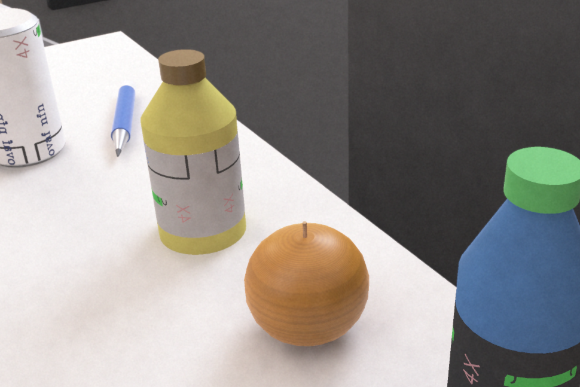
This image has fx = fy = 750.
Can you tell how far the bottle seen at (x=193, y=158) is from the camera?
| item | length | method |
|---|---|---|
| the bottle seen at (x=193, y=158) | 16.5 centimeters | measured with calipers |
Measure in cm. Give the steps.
True size = 16.5 cm (your figure)
Edge pixels: (178, 50), (207, 253)
Size in the image = sqrt((207 - 178)^2 + (253 - 50)^2) = 205 px
Depth = focal length * true size / size in the image = 750 * 16.5 / 205 = 60.4 cm
